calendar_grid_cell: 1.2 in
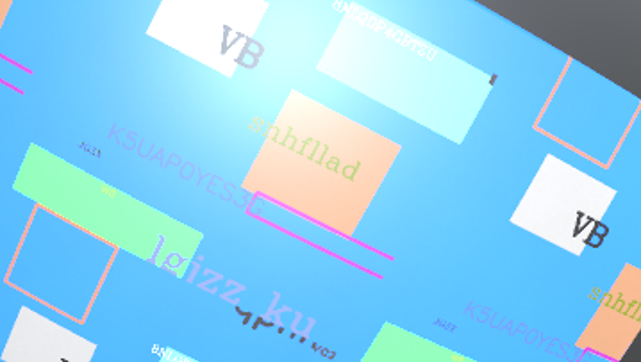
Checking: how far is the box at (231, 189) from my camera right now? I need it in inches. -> Approx. 6.6 in.
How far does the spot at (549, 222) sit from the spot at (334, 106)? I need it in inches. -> Approx. 2.3 in.
